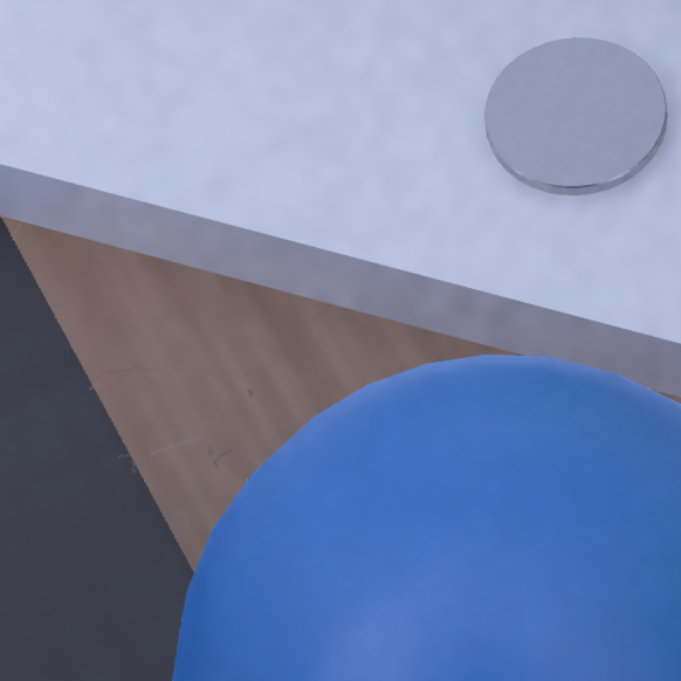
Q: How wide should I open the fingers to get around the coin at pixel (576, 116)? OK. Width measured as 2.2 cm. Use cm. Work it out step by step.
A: True span ≈ 2.2 cm (your figure)
There's nothing to calculate: the width is 2.2 cm.
